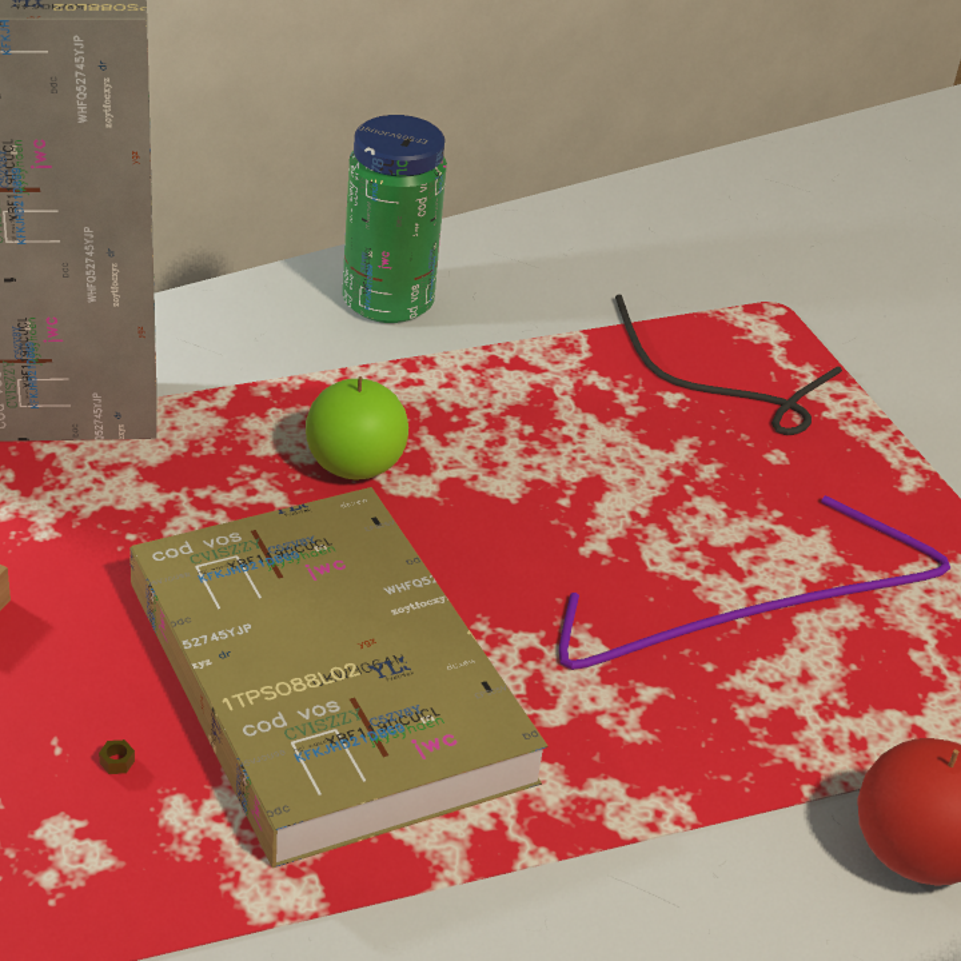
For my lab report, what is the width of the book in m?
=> 0.157 meters
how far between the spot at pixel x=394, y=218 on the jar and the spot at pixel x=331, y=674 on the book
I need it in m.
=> 0.375 meters
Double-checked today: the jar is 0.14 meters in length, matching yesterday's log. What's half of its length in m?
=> 0.07 meters
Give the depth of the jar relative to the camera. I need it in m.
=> 1.215 meters
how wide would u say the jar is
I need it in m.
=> 0.063 meters
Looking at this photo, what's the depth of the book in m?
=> 0.969 meters
